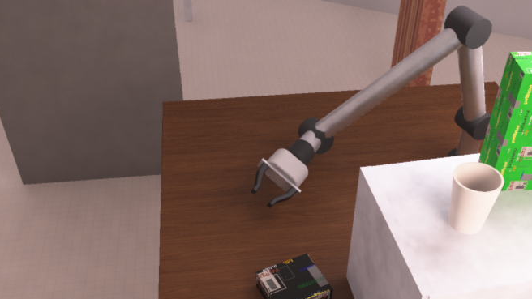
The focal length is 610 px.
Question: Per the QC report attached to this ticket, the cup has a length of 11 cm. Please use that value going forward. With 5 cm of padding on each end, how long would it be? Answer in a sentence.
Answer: That comes to 21 cm.

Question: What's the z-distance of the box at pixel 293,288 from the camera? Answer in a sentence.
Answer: The distance from the camera to the box at pixel 293,288 is 119.5 cm.

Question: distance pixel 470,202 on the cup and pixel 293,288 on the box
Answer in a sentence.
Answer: In the real scene, pixel 470,202 on the cup and pixel 293,288 on the box are separated by 42 cm, point to point.

